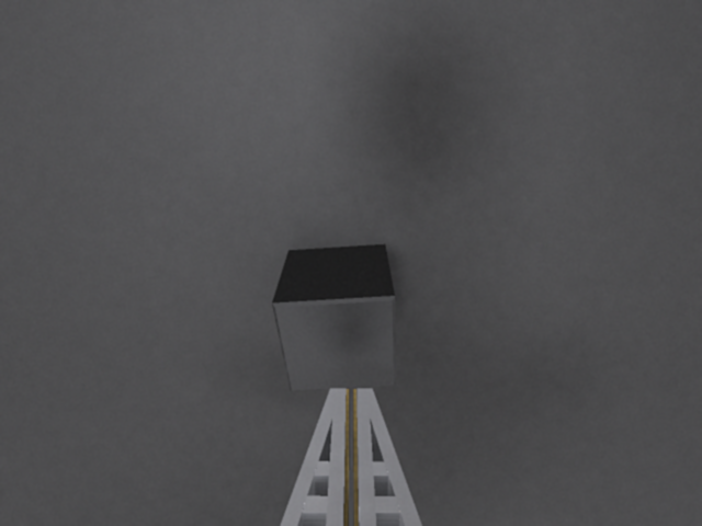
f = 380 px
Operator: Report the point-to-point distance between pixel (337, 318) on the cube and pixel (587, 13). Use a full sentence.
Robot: The direct distance between pixel (337, 318) on the cube and pixel (587, 13) works out to 101mm.
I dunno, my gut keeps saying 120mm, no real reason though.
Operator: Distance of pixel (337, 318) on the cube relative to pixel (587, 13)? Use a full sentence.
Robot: Measured in 3D, the distance from pixel (337, 318) on the cube to pixel (587, 13) is 101mm.
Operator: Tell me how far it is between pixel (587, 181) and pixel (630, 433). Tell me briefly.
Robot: The 3D distance between pixel (587, 181) and pixel (630, 433) comes to 131mm.
